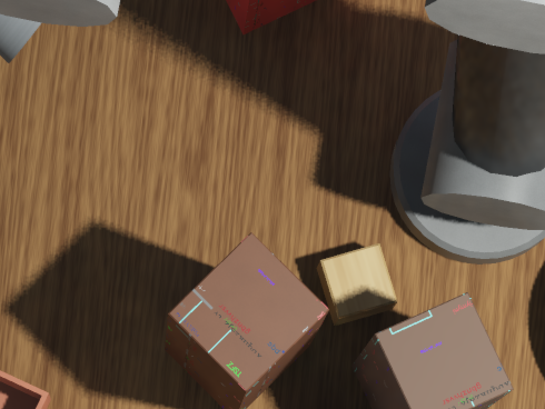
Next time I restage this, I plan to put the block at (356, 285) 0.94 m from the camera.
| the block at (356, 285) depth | 1.95 m |
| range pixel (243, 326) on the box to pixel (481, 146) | 0.19 m |
